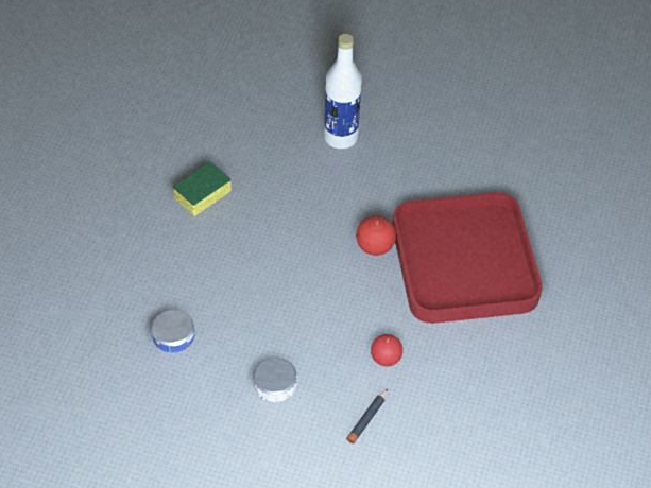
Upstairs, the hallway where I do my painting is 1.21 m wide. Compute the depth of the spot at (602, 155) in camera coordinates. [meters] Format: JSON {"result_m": 3.11}
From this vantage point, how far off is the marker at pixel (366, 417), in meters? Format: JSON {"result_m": 2.68}
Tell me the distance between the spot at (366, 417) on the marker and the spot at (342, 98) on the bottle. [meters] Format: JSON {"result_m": 0.71}
